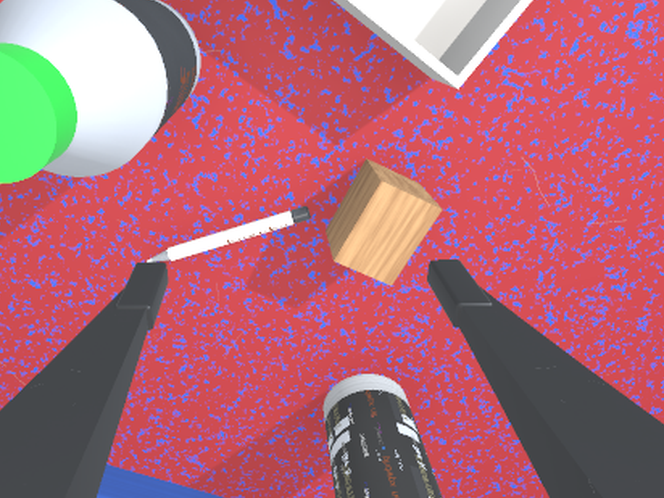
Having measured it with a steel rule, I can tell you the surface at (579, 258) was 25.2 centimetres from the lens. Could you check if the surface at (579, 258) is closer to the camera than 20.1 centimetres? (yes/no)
no
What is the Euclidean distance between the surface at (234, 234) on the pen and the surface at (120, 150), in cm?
around 10.7 centimetres
